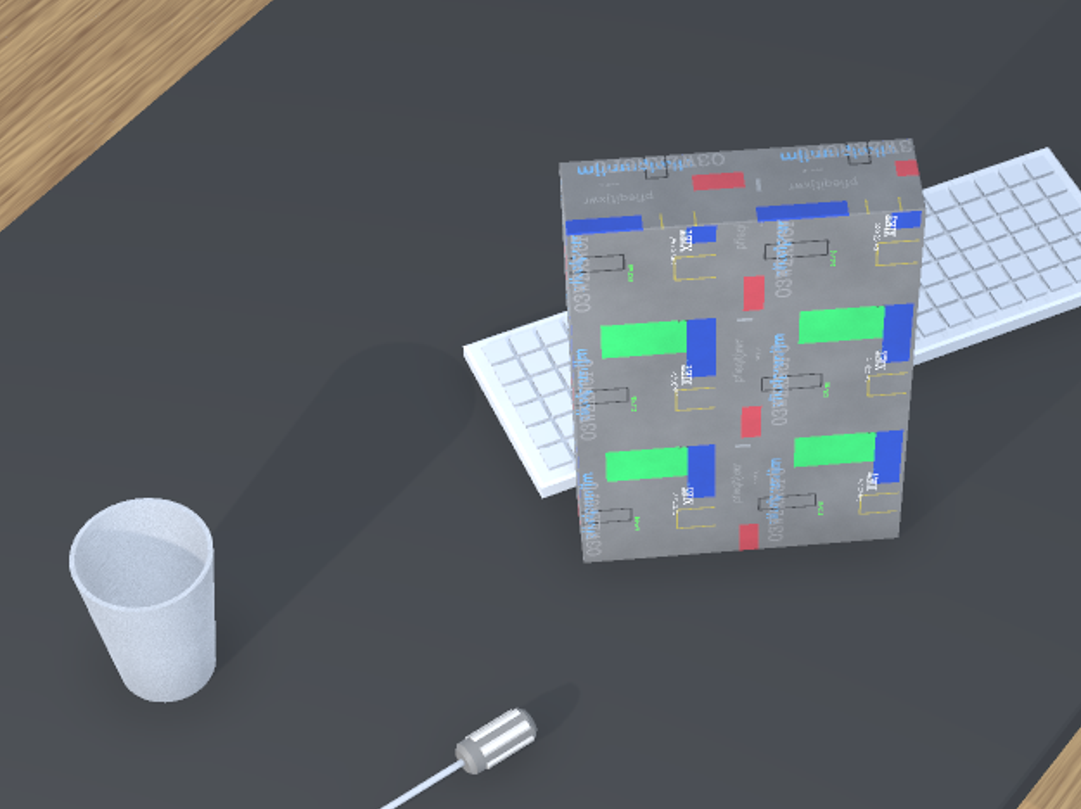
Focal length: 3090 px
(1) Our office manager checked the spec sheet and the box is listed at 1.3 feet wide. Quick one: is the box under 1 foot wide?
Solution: No
